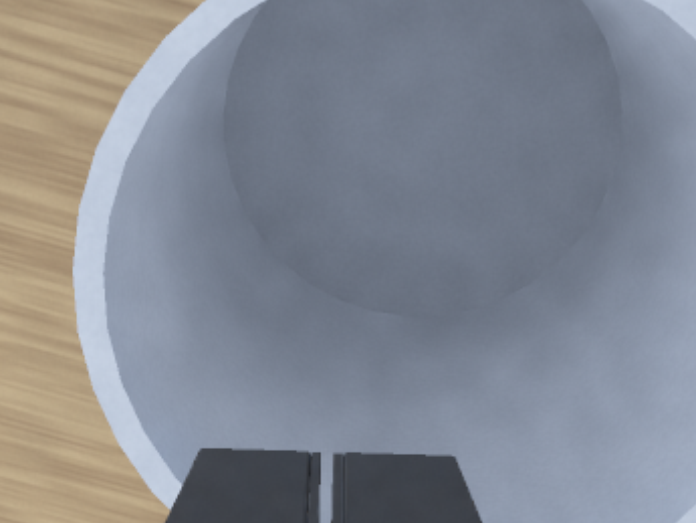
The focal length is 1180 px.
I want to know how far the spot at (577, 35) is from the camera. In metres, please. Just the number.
0.192
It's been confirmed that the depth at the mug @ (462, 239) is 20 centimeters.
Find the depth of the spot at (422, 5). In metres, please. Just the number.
0.189
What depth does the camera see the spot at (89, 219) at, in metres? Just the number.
0.111
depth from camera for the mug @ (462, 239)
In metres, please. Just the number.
0.2
